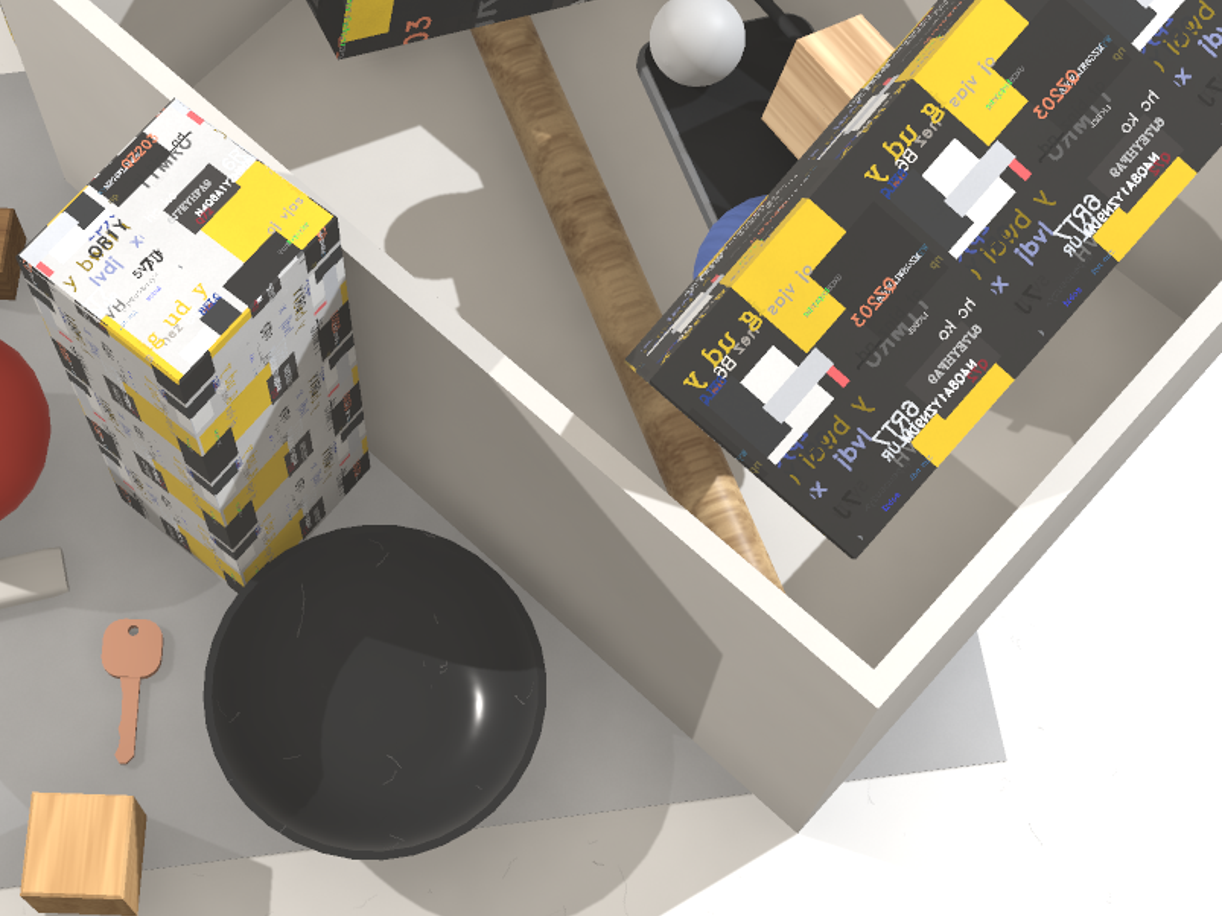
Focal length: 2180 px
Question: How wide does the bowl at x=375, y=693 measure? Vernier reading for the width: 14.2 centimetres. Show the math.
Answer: Real span ≈ 14.2 cm (from the question)
No estimate is needed, so the answer is 14.2 cm.
